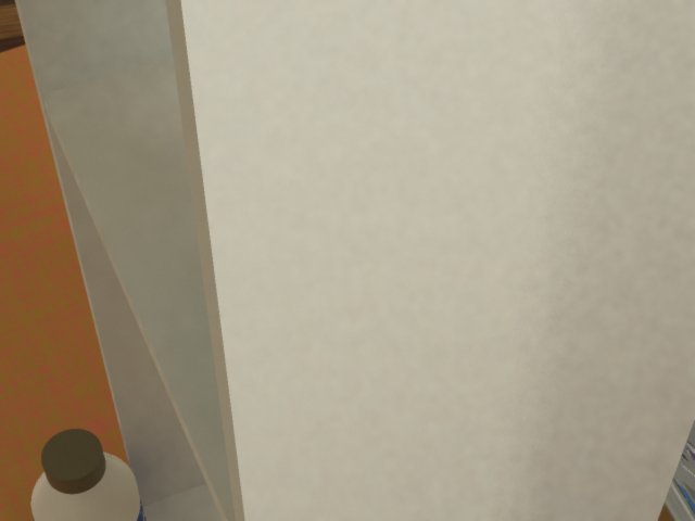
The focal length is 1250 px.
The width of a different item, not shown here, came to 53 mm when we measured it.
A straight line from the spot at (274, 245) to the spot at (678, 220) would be 114 mm long.
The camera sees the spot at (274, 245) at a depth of 255 mm.
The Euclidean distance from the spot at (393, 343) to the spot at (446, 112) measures 71 mm.
